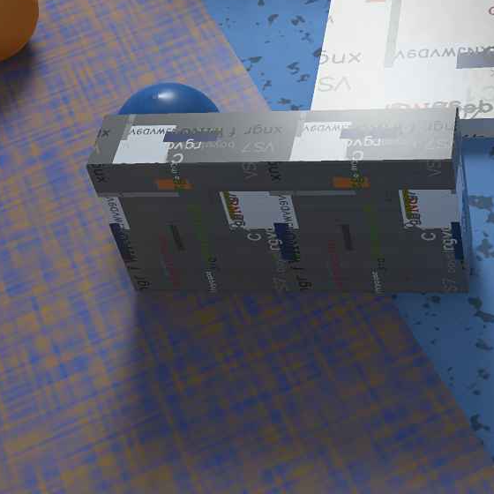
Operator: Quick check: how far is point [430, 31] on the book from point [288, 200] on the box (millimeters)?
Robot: 217 mm
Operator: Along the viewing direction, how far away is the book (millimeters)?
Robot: 811 mm
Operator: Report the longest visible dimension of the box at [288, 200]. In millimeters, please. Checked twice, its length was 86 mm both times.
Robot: 86 mm
